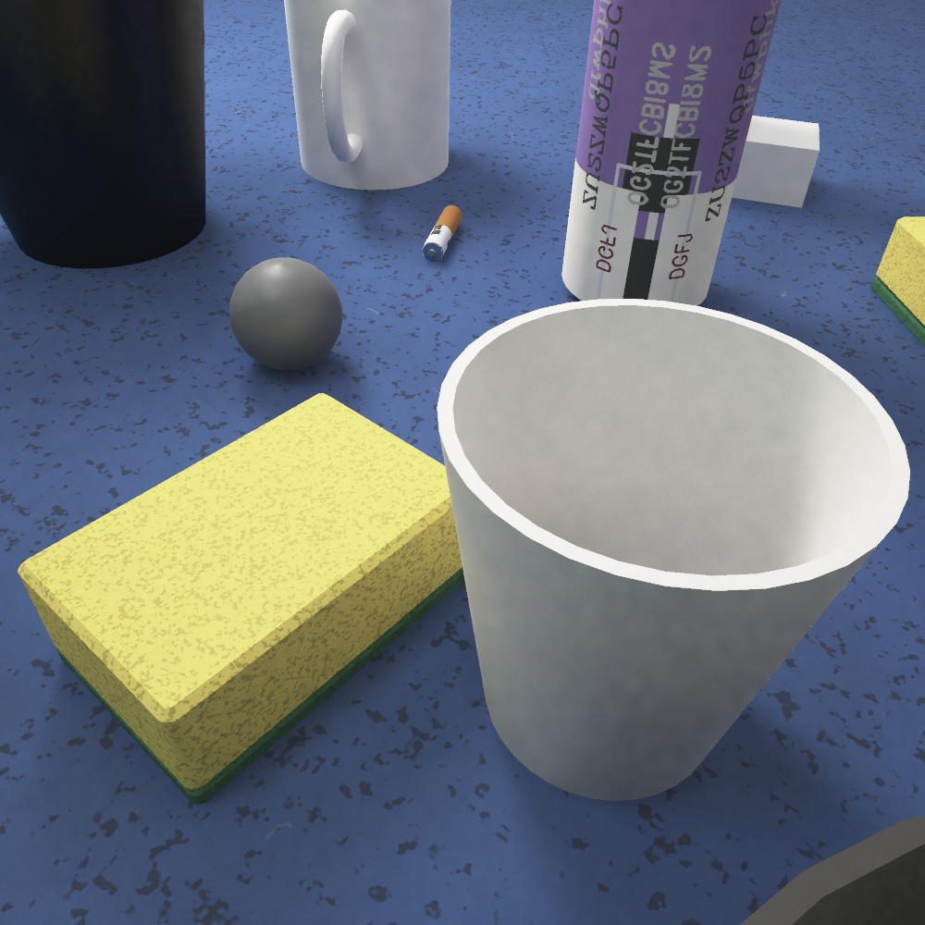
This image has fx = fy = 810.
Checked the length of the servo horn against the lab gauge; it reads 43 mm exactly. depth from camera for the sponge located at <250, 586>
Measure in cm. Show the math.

True size ≈ 10.2 cm
Endpoints: (96, 698), (398, 438)
Apparent size = √((398 − 96)² + (698 − 438)²) = 399 px
Distance from the camera = focal length × true size / apparent size = 810 × 10.2 / 399 = 20.7 cm
